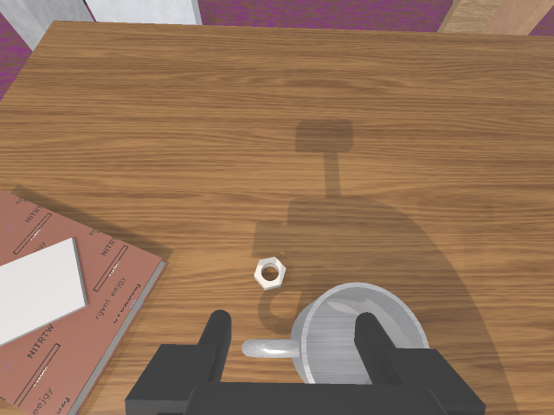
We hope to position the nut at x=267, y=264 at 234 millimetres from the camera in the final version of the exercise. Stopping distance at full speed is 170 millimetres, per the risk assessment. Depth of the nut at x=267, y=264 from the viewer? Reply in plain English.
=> It's about 241 millimetres away.
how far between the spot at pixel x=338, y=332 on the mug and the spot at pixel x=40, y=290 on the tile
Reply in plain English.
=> approx 251 millimetres
